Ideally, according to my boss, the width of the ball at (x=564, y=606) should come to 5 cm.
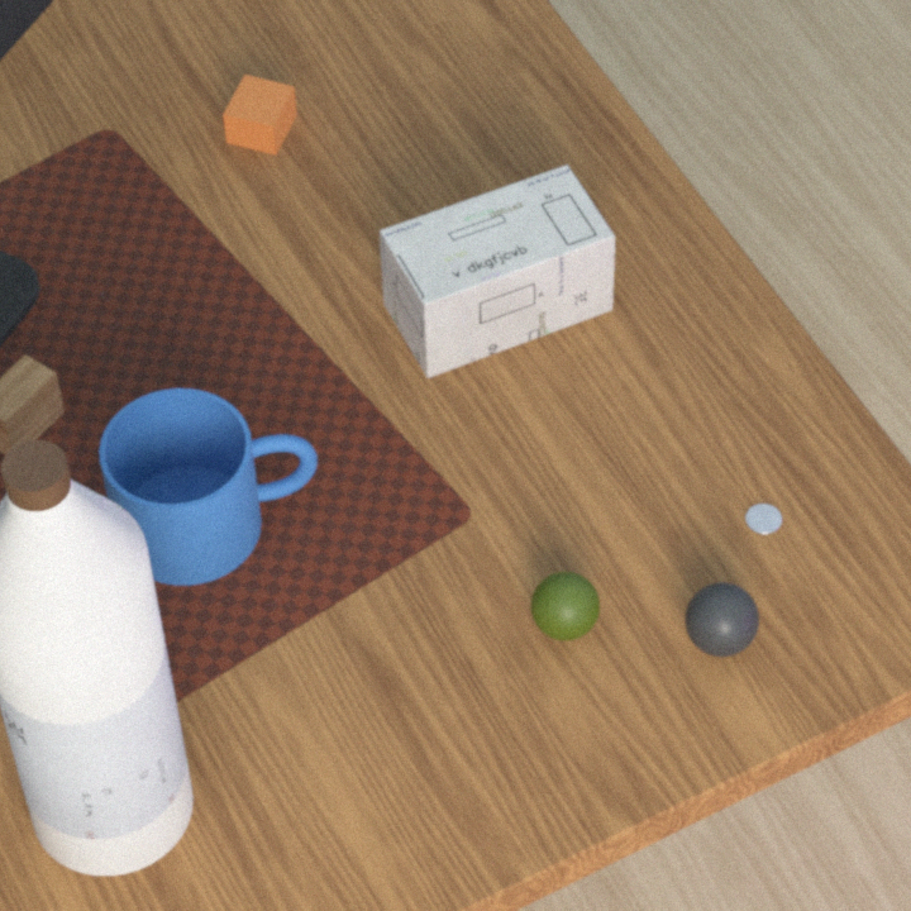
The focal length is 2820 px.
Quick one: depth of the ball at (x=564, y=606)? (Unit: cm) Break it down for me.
Real size ≈ 3.8 cm
Edges: (532, 606), (599, 606)
Size in the image = 599 − 532 = 67 px
Depth = focal length × real size / size in the image = 2820 × 3.8 / 67 = 159.9 cm
